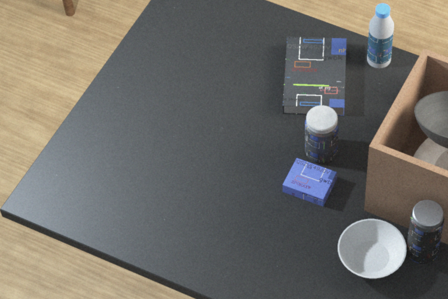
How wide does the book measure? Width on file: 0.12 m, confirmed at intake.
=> 0.12 m
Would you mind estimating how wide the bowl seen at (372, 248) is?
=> 0.12 m
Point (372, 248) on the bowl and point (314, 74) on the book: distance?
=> 0.41 m
